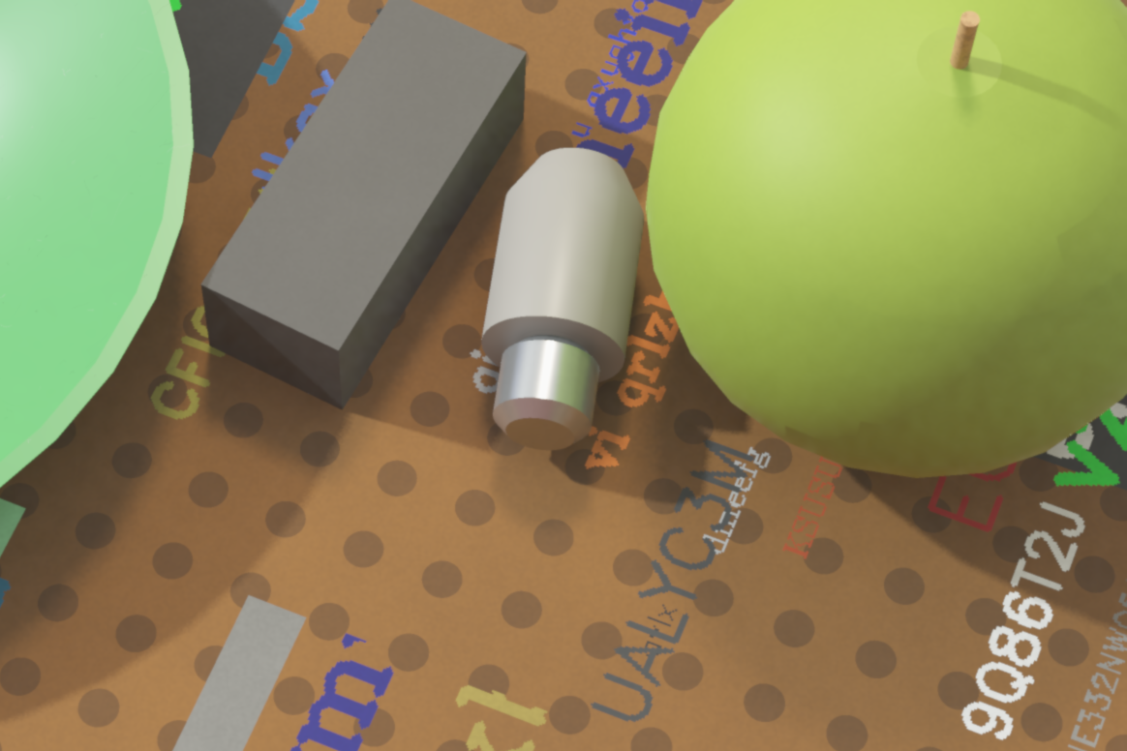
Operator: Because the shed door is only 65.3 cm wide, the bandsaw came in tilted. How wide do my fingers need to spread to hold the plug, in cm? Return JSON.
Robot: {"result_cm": 2.1}
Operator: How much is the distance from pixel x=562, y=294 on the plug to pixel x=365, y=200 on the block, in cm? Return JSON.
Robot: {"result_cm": 3.4}
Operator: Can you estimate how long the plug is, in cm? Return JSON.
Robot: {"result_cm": 4.7}
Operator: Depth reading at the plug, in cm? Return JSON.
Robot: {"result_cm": 47.5}
